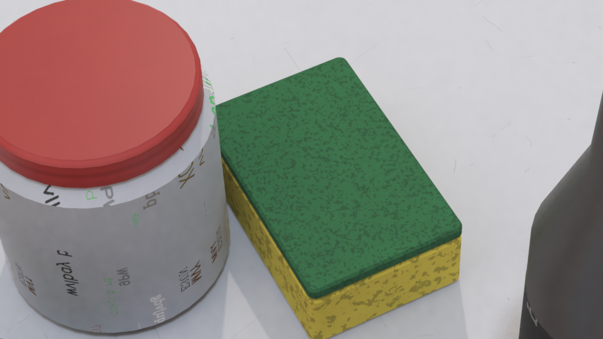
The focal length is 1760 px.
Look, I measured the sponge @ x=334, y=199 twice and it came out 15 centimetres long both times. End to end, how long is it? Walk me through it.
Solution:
Physical size ≈ 15.0 cm (from the question)
No estimate is needed, so the answer is 15.0 cm.
